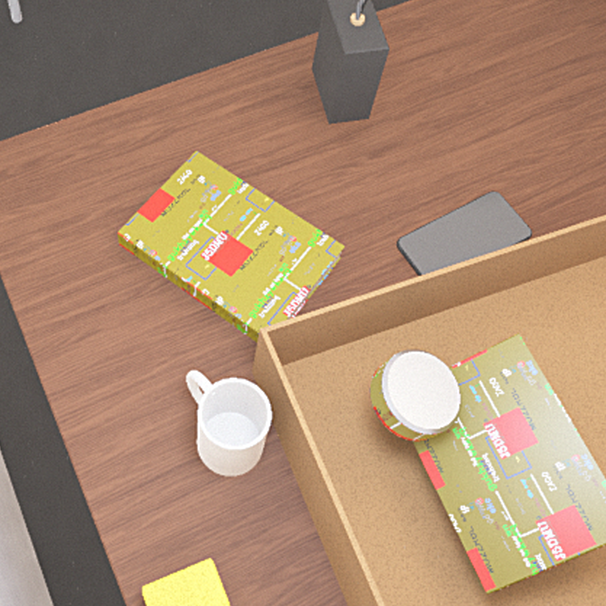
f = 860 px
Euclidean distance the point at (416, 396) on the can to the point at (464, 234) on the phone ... 295 mm
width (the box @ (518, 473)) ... 143 mm
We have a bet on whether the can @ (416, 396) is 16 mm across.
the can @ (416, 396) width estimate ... 89 mm
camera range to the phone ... 1058 mm
